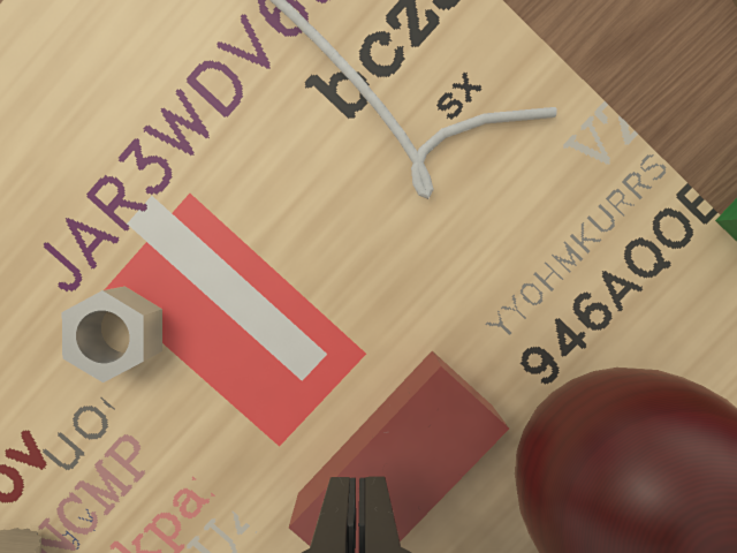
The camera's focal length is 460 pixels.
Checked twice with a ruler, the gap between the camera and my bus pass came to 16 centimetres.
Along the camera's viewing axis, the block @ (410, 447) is 14.1 centimetres out.
